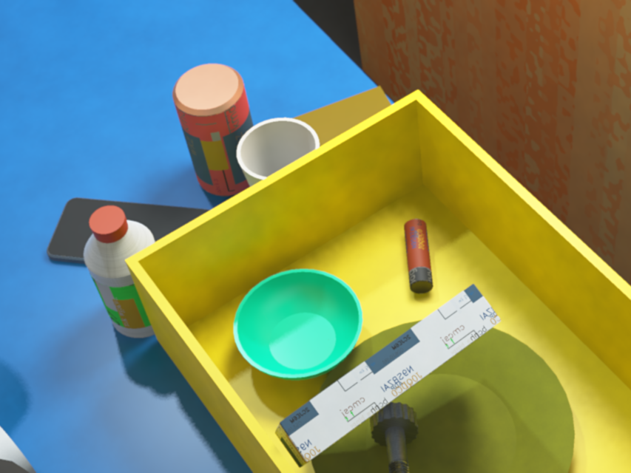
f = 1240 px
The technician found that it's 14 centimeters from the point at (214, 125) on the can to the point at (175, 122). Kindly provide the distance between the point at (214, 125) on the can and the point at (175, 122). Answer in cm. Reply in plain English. That's given as 14 cm.
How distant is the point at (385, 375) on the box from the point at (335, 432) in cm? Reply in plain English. It comes to 4.7 cm.
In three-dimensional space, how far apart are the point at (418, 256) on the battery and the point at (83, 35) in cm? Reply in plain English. Straight line: 43.1 cm.
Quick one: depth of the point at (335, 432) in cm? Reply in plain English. It's 76.4 cm away.
